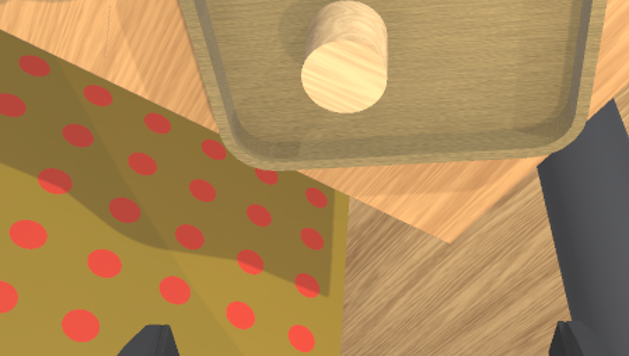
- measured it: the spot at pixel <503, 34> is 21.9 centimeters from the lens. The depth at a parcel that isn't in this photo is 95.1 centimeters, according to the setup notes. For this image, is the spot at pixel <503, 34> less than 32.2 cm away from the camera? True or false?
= True
